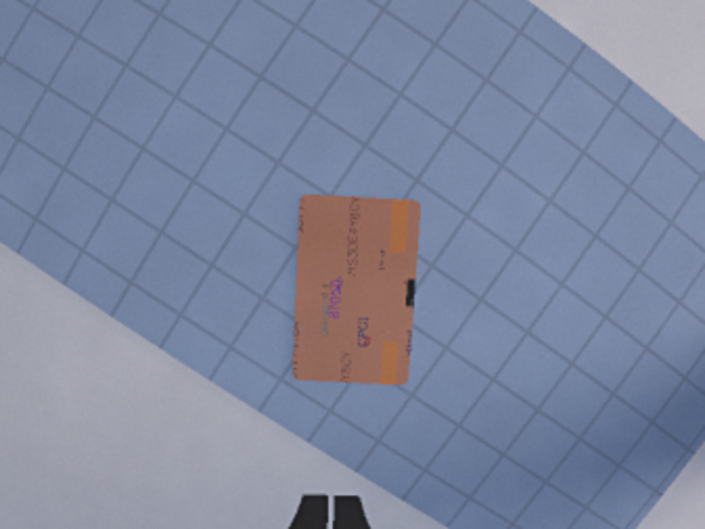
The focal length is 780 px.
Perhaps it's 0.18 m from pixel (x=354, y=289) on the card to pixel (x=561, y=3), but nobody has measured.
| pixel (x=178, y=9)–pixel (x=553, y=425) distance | 0.263 m |
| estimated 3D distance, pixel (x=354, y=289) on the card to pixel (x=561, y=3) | 0.163 m |
